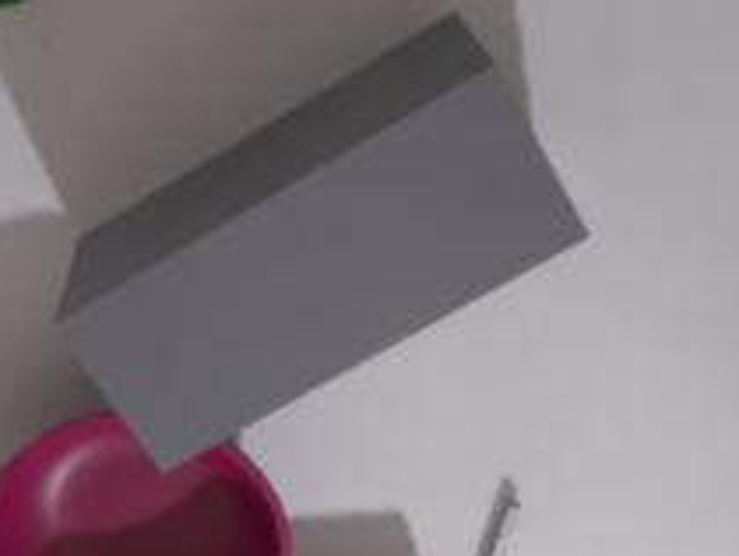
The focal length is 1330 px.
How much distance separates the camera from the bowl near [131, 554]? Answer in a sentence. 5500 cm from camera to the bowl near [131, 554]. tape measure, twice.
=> About 35.2 cm, going by the photo. Is 5500 cm a typo?
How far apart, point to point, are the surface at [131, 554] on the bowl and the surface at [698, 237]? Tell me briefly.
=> Approximately 16.8 cm.
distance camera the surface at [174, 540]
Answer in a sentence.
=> I'd say 35.1 cm.
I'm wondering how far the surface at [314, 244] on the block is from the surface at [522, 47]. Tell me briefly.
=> 7.8 cm
